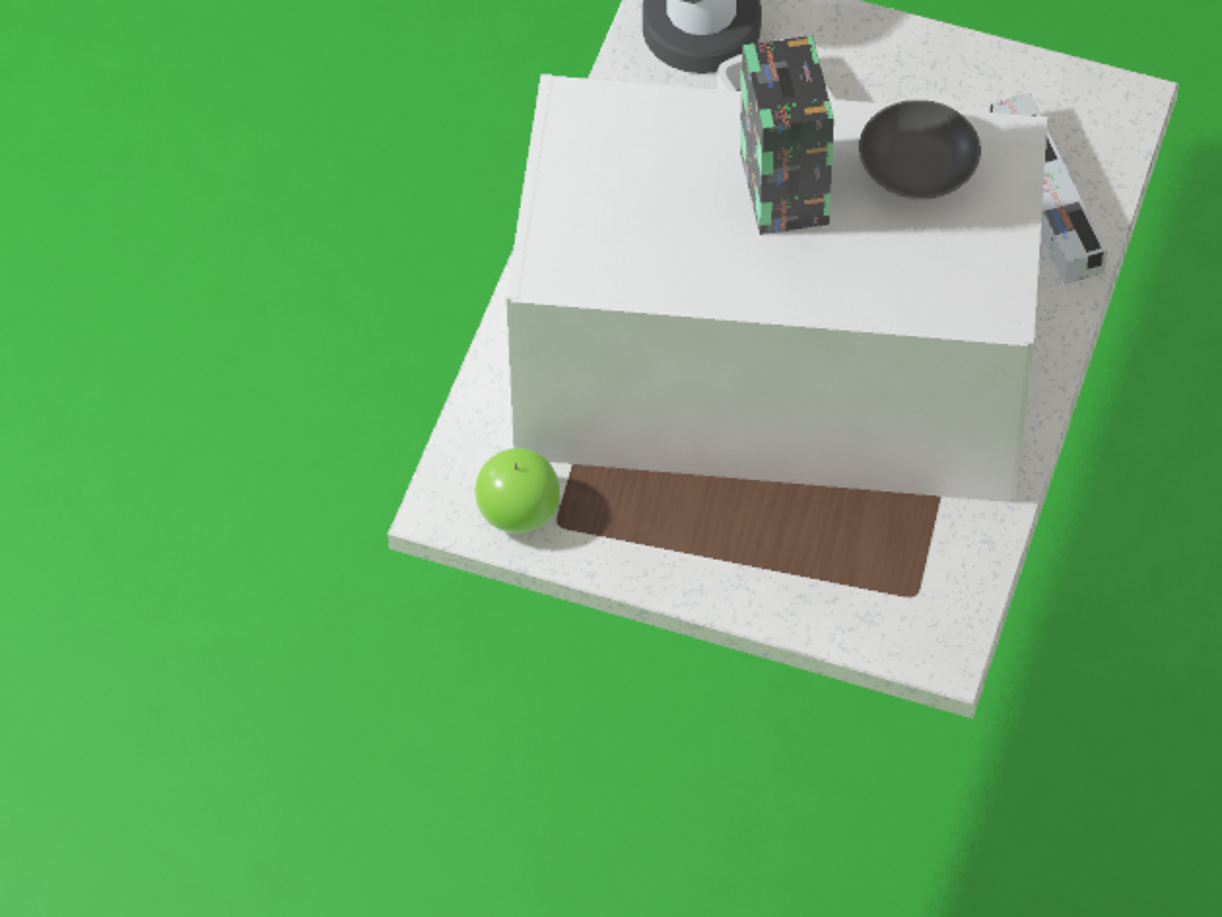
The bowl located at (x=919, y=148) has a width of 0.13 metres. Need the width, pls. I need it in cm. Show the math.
Real size ≈ 13.0 cm (from the question)
Answer: 13.0 cm
